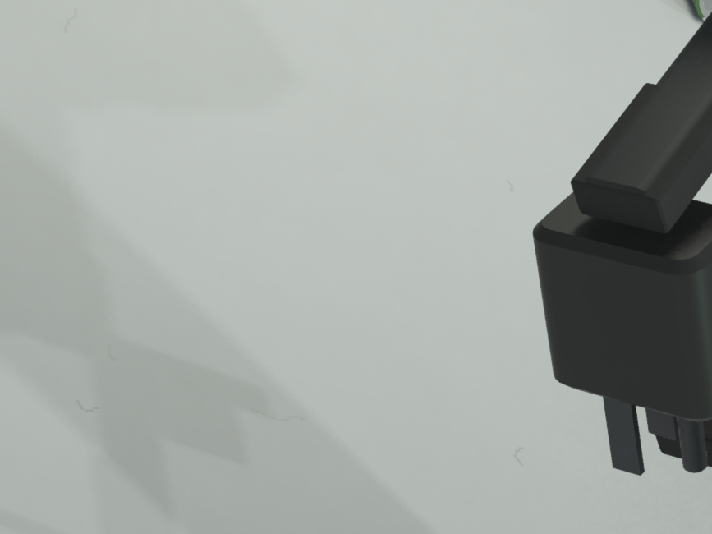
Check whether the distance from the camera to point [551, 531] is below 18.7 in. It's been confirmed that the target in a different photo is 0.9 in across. no
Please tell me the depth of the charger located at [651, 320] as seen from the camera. 24.4 in
